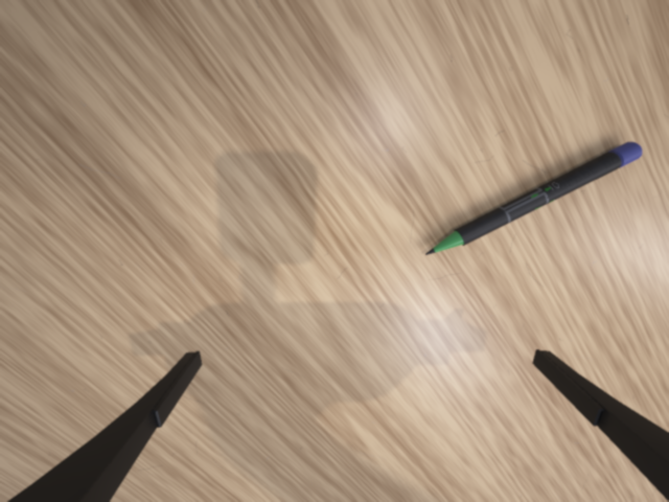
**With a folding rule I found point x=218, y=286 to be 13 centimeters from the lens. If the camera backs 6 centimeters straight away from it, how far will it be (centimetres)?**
That would be 19 centimeters.

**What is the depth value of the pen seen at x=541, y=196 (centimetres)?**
11.2 centimeters.

